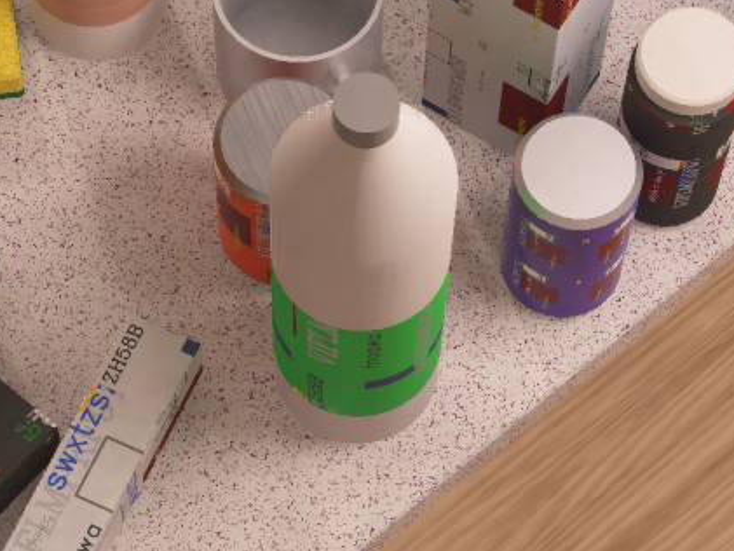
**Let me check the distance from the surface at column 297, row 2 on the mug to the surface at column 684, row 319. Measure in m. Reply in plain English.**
Roughly 1 meter.

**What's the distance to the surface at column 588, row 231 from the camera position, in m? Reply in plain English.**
1.55 meters or so.

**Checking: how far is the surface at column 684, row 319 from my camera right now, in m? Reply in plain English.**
Around 2.65 meters.

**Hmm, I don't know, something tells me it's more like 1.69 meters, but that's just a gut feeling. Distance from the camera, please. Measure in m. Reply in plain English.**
Approximately 2.65 meters.

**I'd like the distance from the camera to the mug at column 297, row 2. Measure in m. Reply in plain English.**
It's 1.72 meters away.

